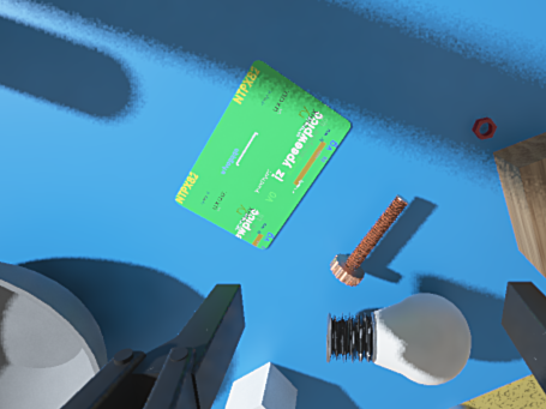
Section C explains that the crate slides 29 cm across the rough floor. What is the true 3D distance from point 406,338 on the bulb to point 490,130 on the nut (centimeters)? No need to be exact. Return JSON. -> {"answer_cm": 11}
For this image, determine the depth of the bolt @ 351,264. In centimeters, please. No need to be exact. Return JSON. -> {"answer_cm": 18}
